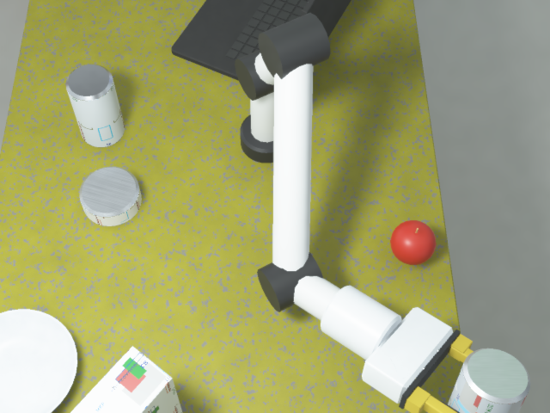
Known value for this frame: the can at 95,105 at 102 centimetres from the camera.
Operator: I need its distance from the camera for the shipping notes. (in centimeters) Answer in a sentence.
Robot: That's given as 102 cm.
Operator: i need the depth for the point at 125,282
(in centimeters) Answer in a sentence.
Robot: The camera is 99.8 cm from the point at 125,282.
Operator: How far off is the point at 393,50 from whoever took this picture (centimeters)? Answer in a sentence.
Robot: The depth is 119.5 cm.
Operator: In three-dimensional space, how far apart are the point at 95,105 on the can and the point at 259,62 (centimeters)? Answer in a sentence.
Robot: It comes to 23.1 cm.
